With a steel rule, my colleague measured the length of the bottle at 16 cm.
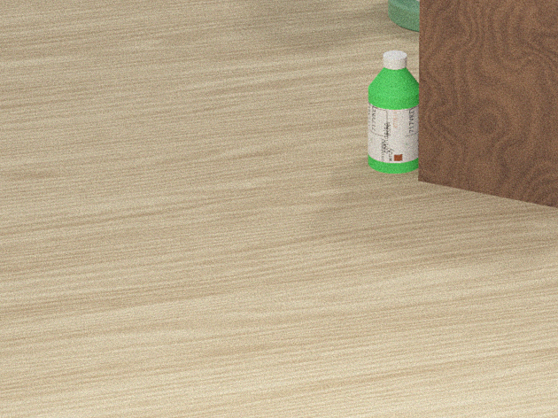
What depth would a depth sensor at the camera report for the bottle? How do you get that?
Physical span = 16.0 cm (given)
Edge pixels: (393, 50), (393, 173)
Span in the image = 173 - 50 = 123 px
Focal length ≈ 2770 px
Depth = focal length * physical span / span in the image = 2770 * 16.0 / 123 = 360.3 cm
